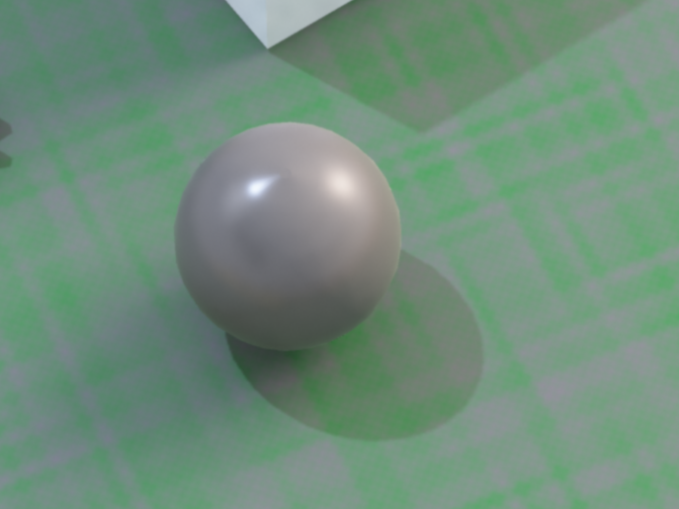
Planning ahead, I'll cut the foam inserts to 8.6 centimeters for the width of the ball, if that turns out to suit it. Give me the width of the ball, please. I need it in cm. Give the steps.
Distance ≈ 71.2 cm
Edge pixels: (174, 236), (400, 236)
Span in the image = 400 - 174 = 226 px
Focal length ≈ 3830 px
Real span = distance × span in the image / focal length = 71.2 × 226 / 3830 = 4.2 cm
